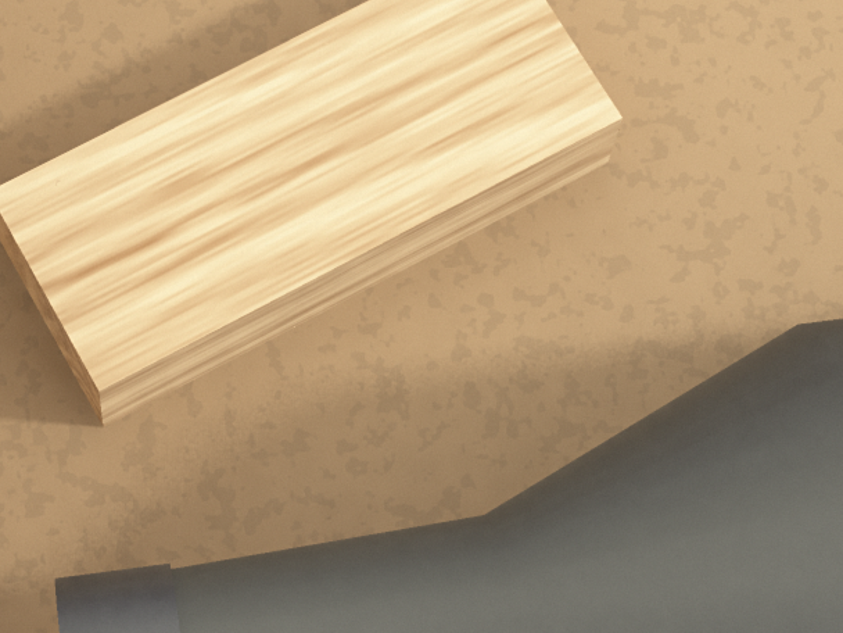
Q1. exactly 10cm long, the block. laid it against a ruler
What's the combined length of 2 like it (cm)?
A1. 20 centimeters

